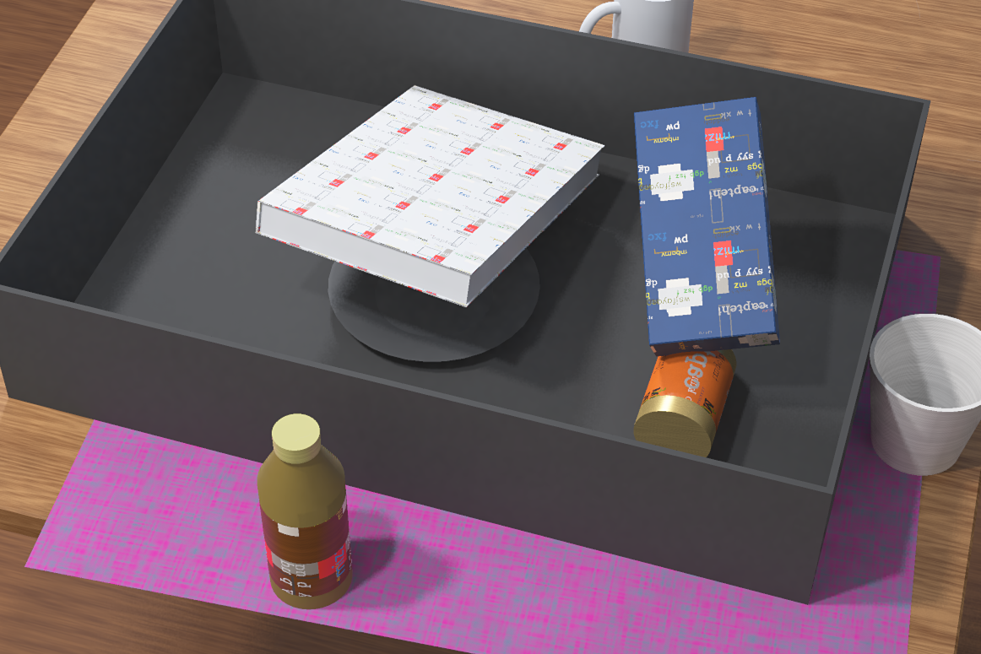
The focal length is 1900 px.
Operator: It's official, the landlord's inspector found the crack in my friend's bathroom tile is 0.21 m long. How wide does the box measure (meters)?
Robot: 0.09 m
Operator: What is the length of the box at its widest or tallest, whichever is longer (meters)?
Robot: 0.18 m
